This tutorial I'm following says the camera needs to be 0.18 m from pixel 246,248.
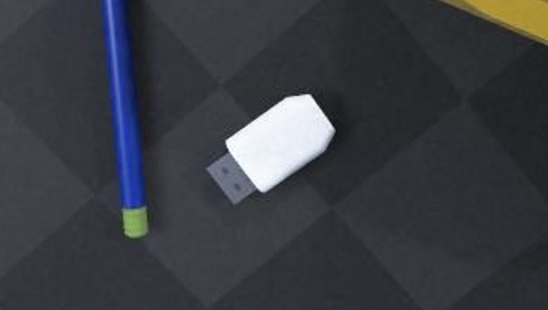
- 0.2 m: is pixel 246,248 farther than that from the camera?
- yes
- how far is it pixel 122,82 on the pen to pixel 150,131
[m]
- 0.02 m
